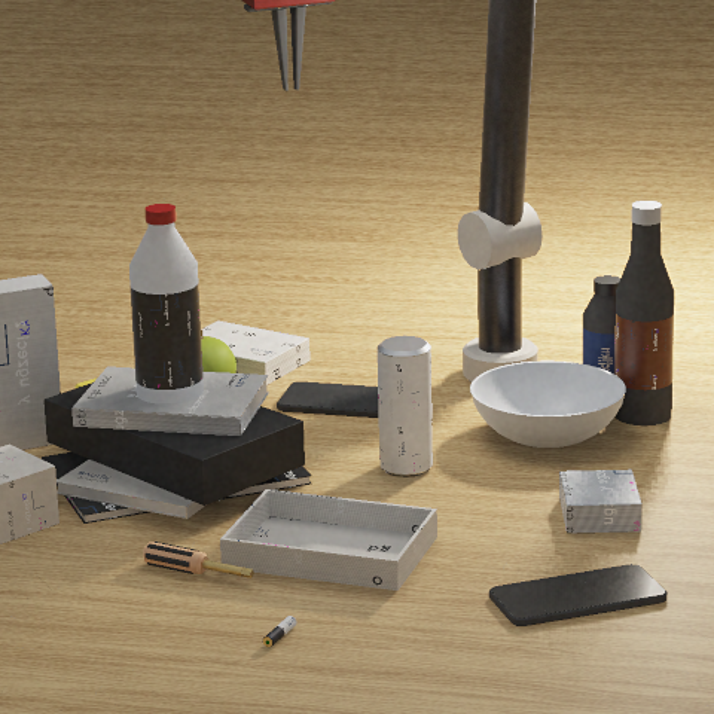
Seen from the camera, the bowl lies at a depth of 8.6 ft.
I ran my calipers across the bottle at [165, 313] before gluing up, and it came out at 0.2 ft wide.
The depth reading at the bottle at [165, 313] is 7.4 ft.
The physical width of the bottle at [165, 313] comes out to 0.2 ft.
